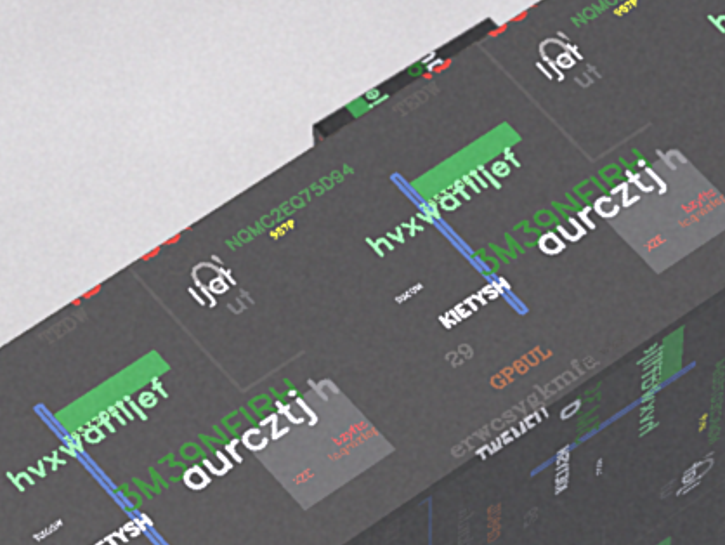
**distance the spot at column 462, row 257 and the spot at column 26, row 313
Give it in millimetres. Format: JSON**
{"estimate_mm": 370}

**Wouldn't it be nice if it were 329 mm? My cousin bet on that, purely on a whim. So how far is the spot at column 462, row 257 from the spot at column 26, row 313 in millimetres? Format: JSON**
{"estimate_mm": 370}

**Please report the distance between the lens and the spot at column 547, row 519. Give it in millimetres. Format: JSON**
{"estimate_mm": 839}

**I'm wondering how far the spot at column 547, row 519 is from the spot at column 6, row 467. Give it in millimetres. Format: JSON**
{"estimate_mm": 76}

